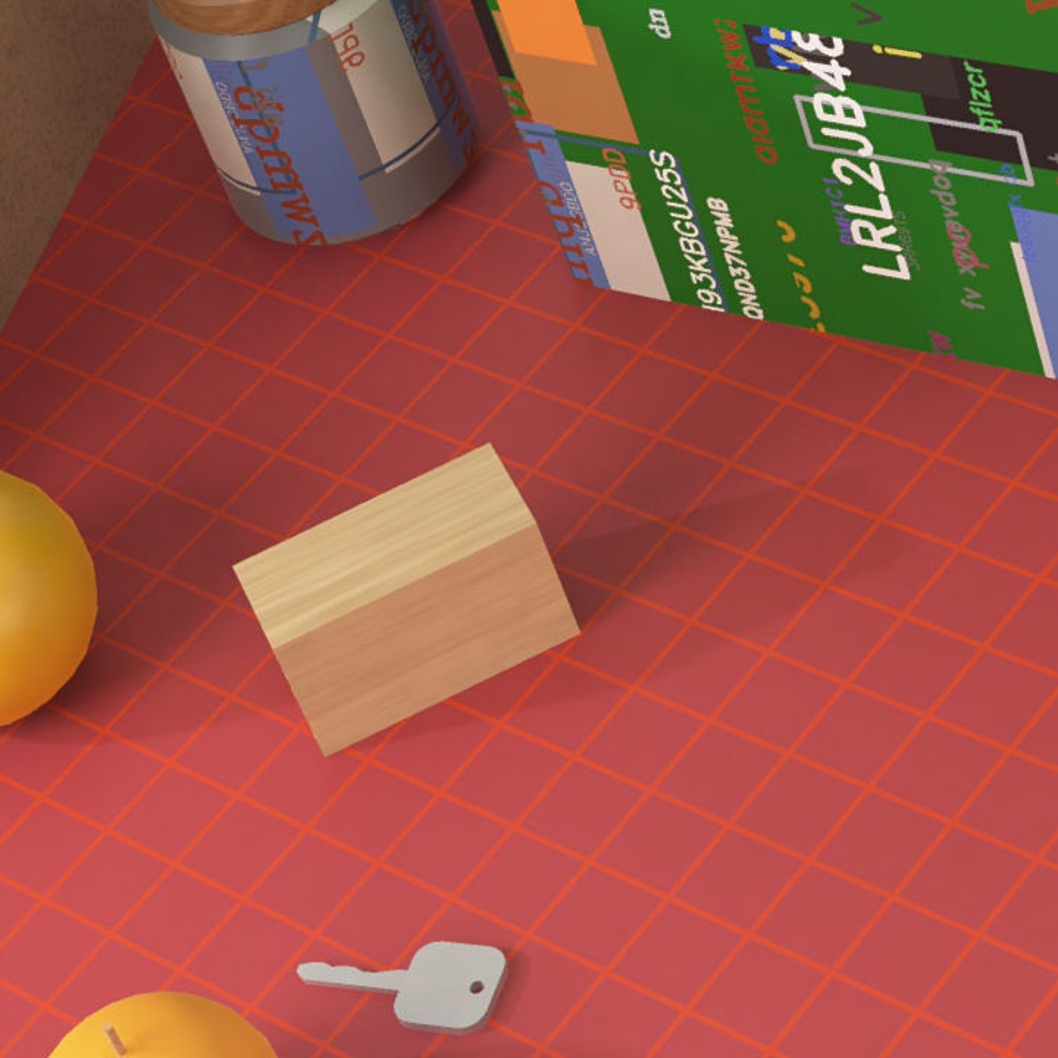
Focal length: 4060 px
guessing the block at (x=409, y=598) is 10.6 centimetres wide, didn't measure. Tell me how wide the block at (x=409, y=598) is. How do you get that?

Depth ≈ 106.8 cm
Edges: (279, 661), (542, 534)
Size in the image = √((542 - 279)² + (661 - 534)²) = 292 px
Physical size = depth · size in the image / focal length = 106.8 · 292 / 4060 = 7.7 cm
